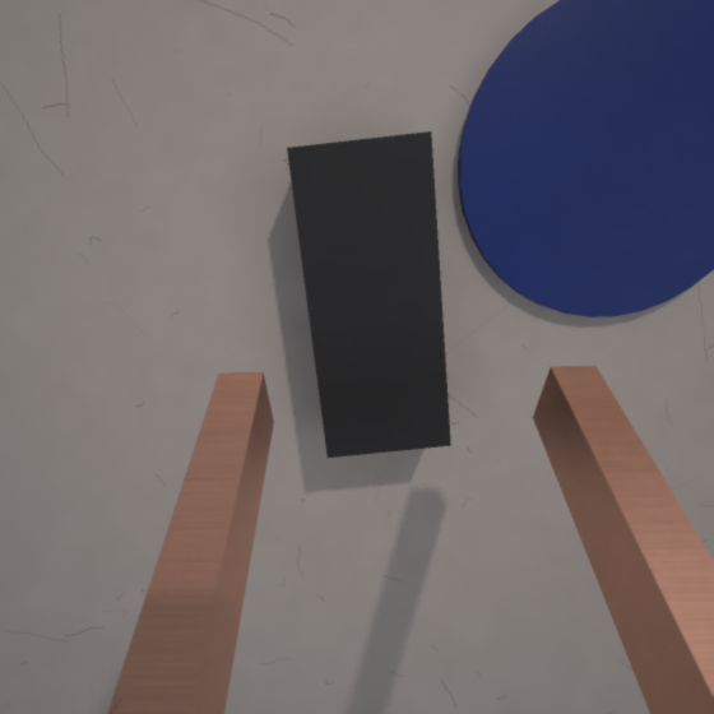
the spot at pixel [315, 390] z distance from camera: 15.7 cm
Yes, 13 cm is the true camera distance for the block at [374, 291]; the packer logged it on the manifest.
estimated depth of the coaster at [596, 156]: 14.1 cm
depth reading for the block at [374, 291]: 13 cm
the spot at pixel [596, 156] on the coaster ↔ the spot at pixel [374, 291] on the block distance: 8.3 cm
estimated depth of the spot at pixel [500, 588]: 18.1 cm
